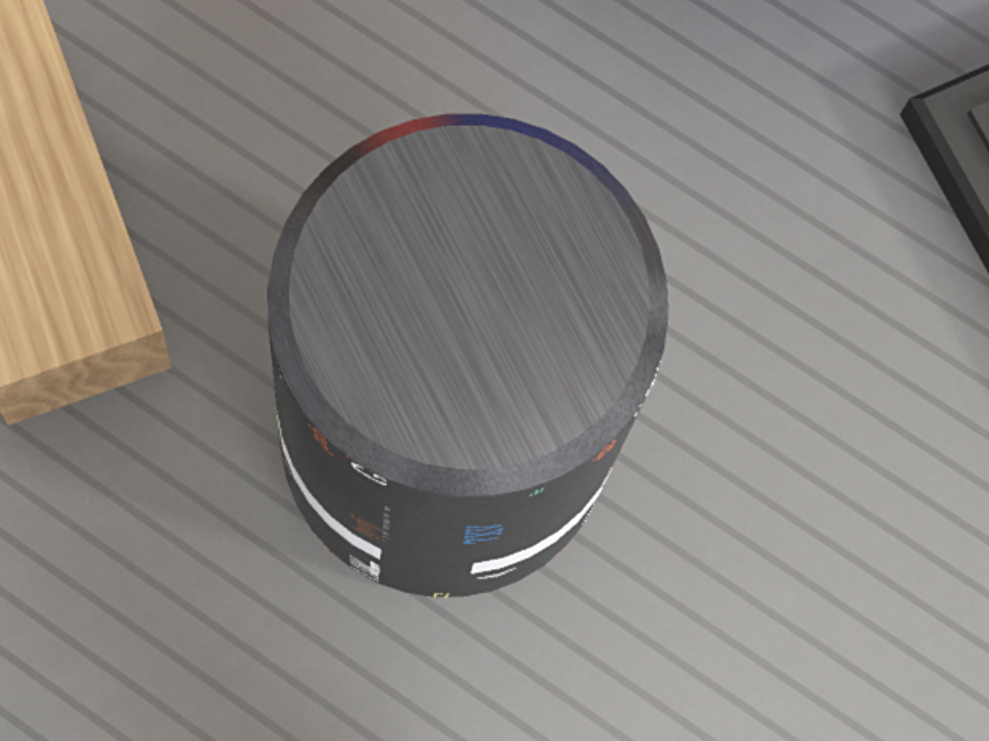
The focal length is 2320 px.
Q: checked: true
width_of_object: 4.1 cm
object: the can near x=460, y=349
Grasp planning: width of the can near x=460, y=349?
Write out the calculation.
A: True size ≈ 4.1 cm (given)
There's nothing to calculate: the width is 4.1 cm.
